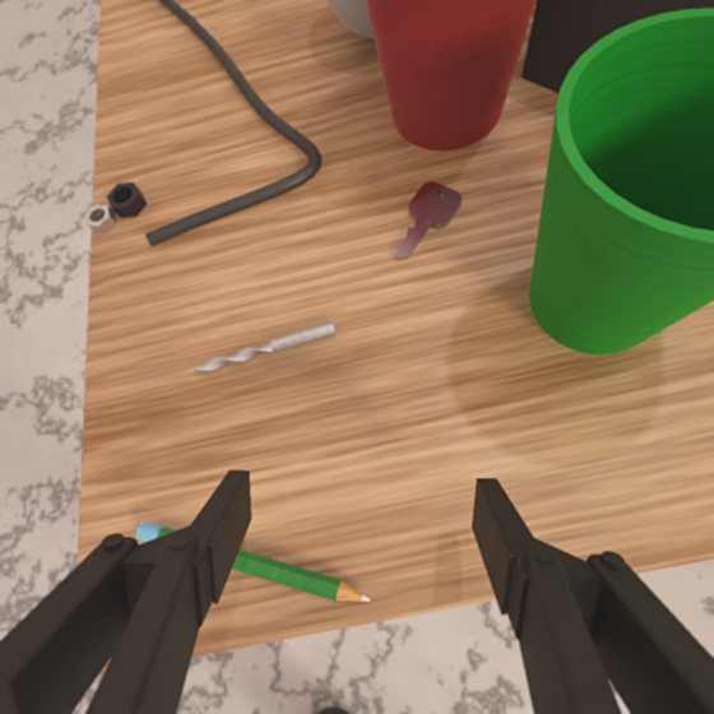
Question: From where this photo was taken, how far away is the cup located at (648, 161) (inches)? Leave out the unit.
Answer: 6.4

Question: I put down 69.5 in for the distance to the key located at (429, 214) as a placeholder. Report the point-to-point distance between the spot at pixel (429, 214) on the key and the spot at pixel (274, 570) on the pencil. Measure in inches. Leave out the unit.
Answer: 6.5

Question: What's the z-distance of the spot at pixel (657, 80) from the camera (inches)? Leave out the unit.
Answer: 5.5

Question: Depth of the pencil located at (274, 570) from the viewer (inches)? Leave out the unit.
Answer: 6.8

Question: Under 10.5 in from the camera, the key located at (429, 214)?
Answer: yes

